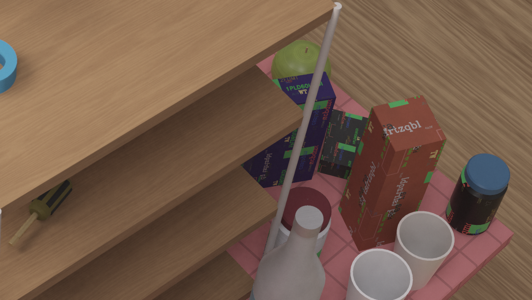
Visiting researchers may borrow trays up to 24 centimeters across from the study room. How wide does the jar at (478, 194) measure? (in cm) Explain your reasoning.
Depth: about 199.7 cm
Edges: (456, 184), (499, 203)
Span in the image = sqrt((499 - 456)^2 + (203 - 184)^2) = 47 px
Focal length: about 1590 px
True span = depth * span in the image / focal length = 199.7 * 47 / 1590 = 5.9 cm
